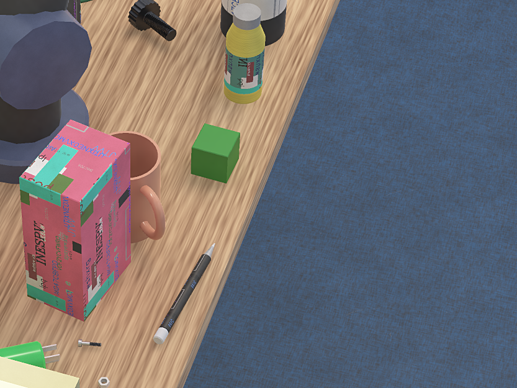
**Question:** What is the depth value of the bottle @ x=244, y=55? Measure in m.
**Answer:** 1.87 metres

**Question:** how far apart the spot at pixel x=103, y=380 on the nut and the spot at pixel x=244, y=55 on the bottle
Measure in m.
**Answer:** 0.43 metres

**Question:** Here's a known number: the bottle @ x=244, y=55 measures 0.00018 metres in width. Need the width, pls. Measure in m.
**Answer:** 0.00018 metres can't be right. It looks like about 0.04 metres.

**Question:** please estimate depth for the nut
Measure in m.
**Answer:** 1.64 metres

